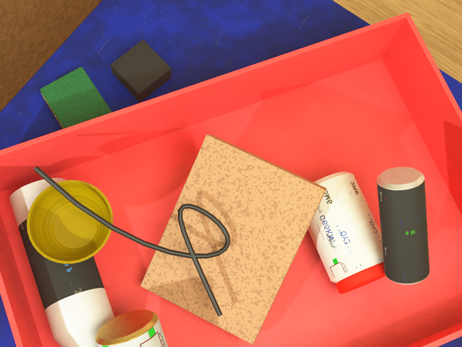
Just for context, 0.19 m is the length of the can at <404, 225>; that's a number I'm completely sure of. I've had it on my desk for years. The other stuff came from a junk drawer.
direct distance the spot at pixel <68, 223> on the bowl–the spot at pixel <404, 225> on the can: 0.54 m
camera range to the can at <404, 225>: 1.04 m
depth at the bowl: 1.12 m
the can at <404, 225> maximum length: 0.19 m
